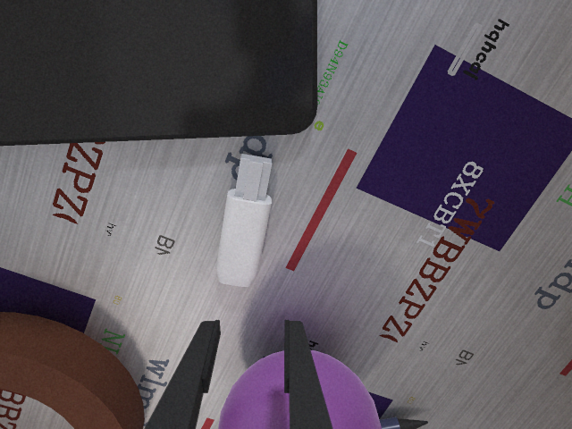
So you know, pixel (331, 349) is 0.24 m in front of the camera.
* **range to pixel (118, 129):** 0.18 m
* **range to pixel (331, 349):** 0.24 m
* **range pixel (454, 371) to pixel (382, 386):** 0.04 m
